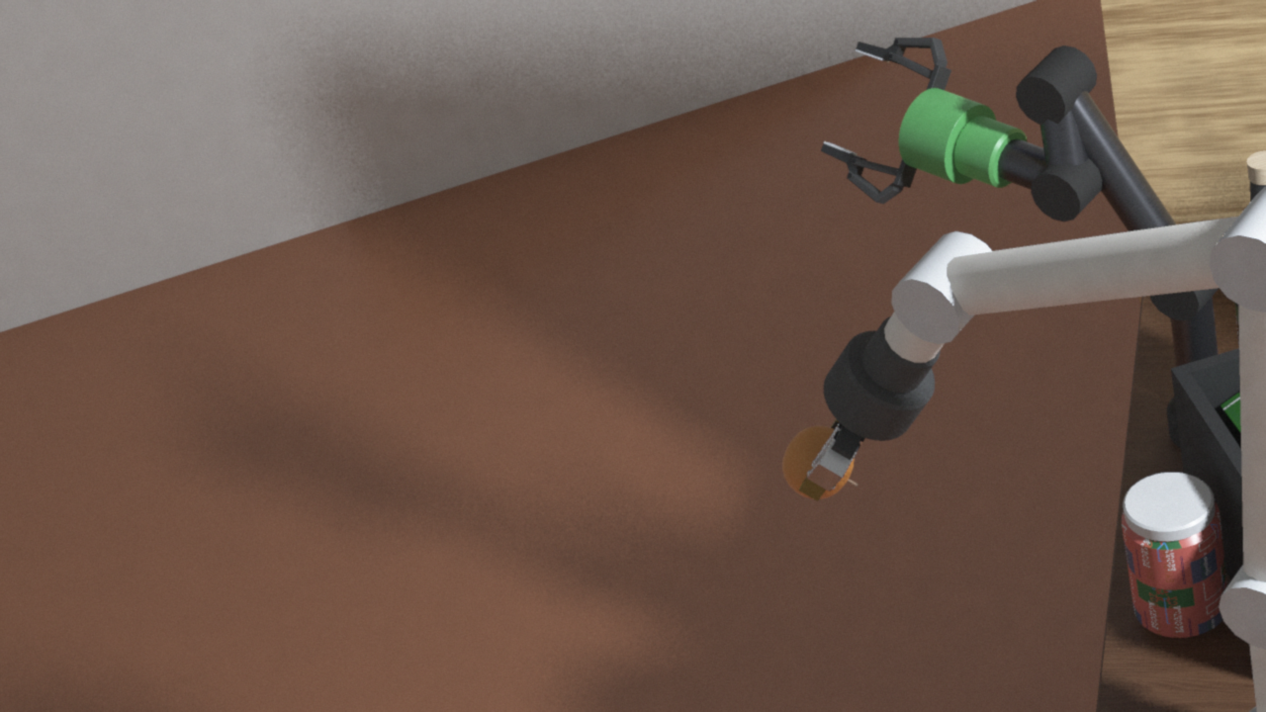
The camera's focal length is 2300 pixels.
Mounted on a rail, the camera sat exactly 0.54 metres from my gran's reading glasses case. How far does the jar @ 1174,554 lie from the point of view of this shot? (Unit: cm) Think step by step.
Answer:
True span ~ 8.2 cm
Opposite edges: (1126, 560), (1223, 549)
Span in pixels = sqrt((1223 - 1126)**2 + (560 - 549)**2) = 98 px
Depth = focal length * true span / span in pixels = 2300 * 8.2 / 98 = 192.4 cm
